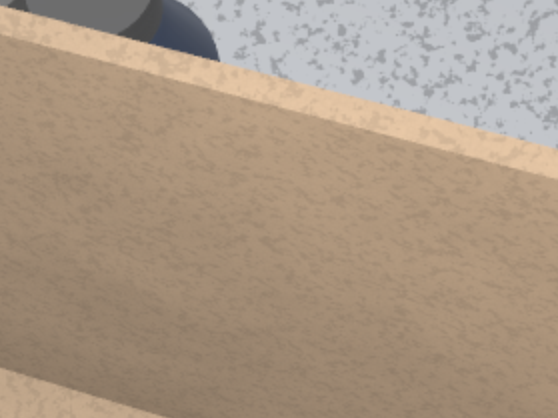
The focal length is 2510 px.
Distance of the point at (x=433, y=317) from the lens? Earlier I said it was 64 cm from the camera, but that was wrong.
I'd estimate 54 cm.
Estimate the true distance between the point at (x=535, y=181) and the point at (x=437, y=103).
roughly 25.2 cm
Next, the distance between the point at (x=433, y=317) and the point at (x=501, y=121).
I get 17.5 cm.
